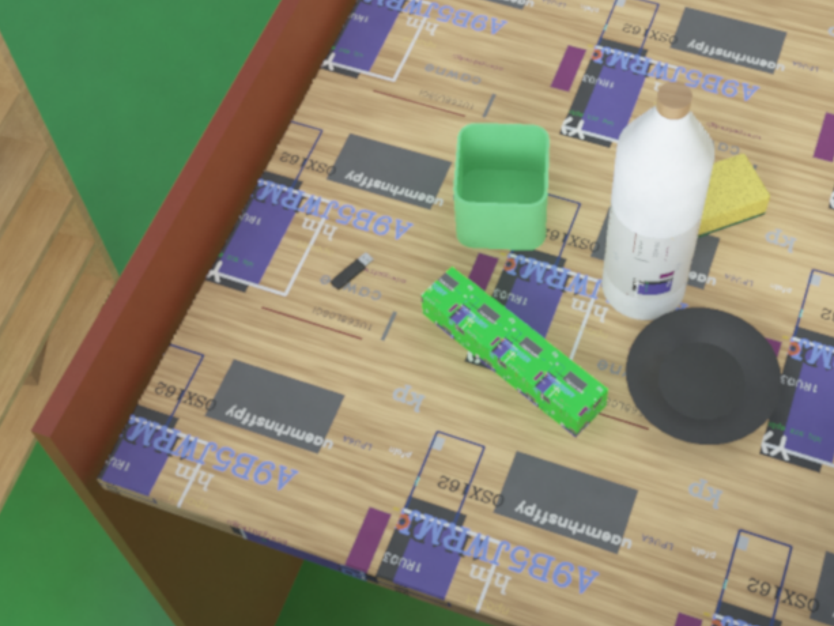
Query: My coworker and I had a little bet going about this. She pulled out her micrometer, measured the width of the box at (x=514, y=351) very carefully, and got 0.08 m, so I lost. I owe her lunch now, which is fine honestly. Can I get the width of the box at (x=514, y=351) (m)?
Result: 0.08 m
